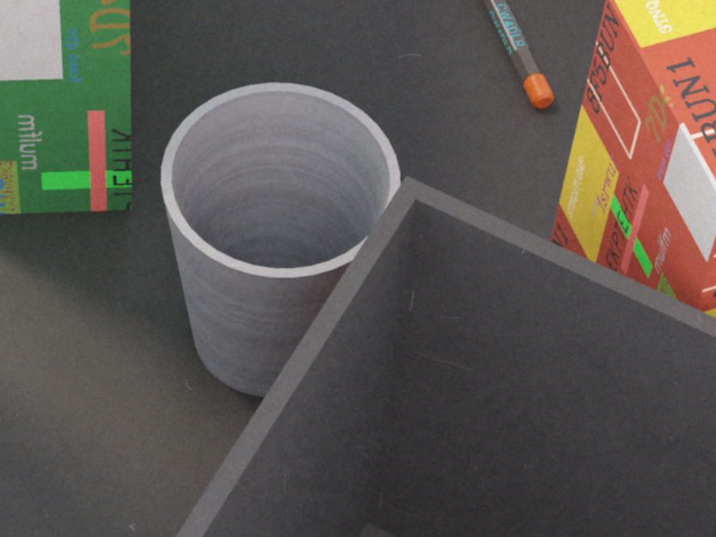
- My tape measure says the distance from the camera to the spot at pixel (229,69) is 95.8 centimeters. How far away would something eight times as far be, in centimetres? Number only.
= 766.4
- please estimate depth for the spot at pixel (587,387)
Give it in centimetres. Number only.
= 72.5
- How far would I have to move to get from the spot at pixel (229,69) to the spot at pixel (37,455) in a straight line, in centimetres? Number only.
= 18
